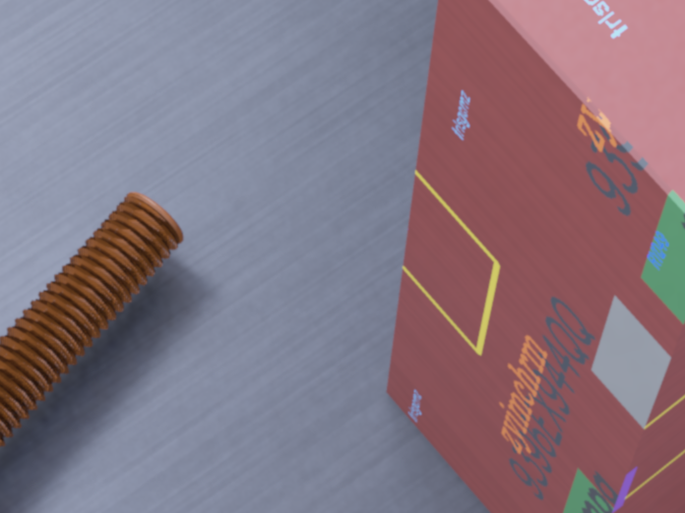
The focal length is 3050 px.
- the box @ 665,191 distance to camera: 0.449 m
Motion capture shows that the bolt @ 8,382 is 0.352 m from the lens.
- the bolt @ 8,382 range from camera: 0.352 m
